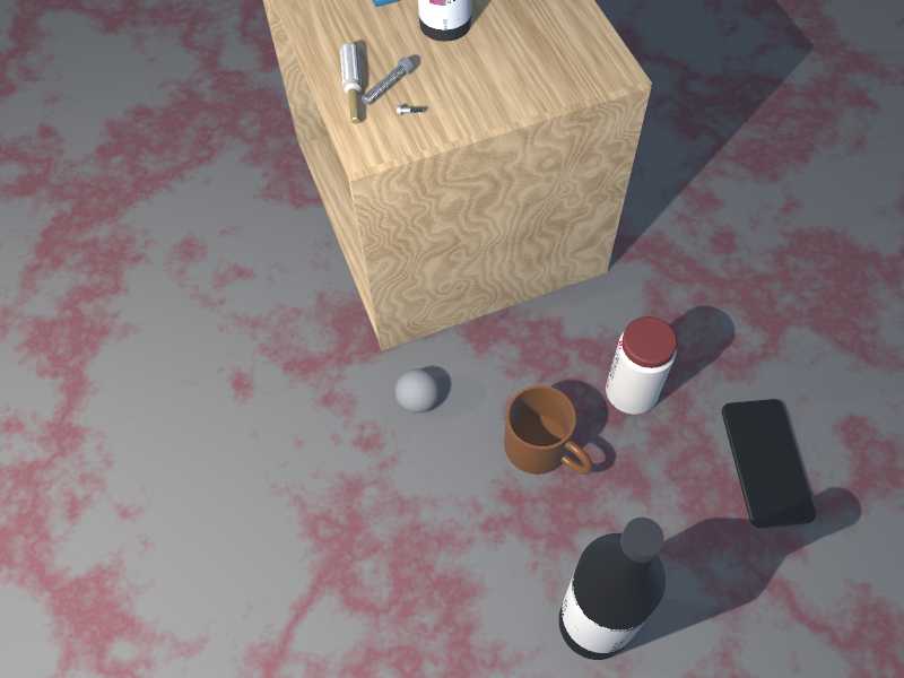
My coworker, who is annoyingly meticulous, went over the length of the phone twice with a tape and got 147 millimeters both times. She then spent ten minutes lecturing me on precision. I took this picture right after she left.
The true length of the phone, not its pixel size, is 147 millimeters.
